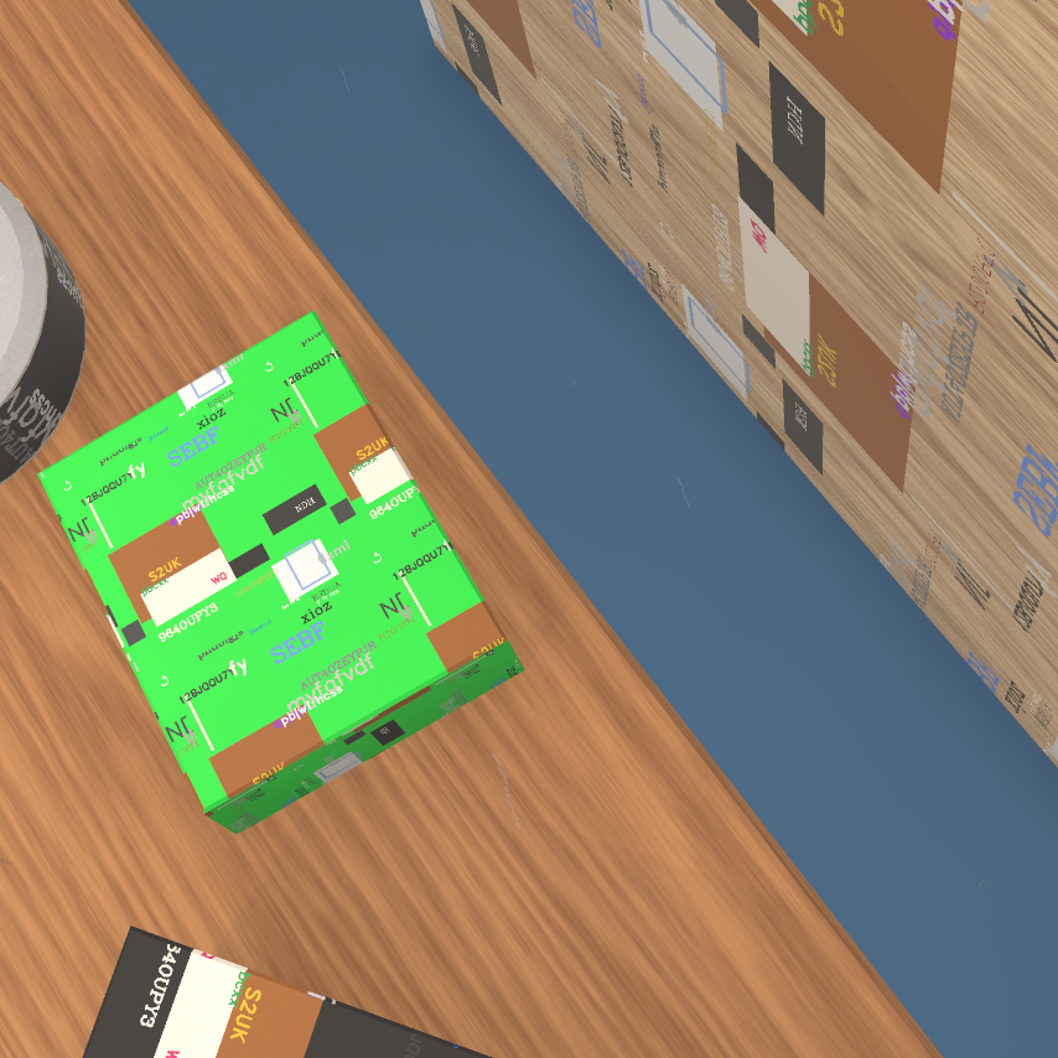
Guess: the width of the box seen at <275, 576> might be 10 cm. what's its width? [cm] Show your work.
Distance ≈ 41.5 cm
Opposite edges: (129, 660), (419, 489)
Size in the image = √((419 − 129)² + (660 − 489)²) = 337 px
Focal length ≈ 1930 px
Real size = distance × size in the image ÷ focal length = 41.5 × 337 ÷ 1930 = 7.2 cm
